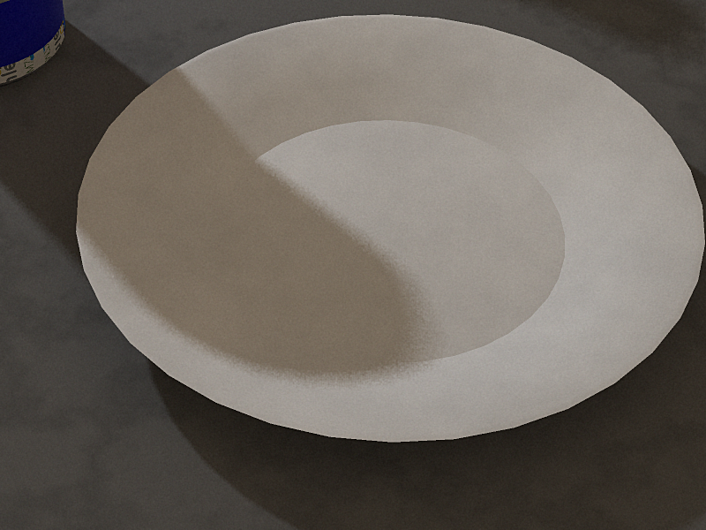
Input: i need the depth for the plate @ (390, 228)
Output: 63.4 centimetres or so.
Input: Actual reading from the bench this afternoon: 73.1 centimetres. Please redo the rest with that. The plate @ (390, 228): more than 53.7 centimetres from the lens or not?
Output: yes
